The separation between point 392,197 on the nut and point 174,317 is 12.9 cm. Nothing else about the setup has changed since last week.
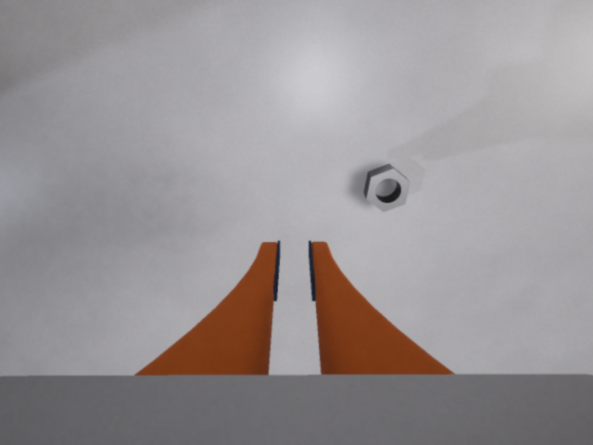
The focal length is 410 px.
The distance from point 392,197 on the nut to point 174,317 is 12.9 cm.
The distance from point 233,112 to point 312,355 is 13.6 cm.
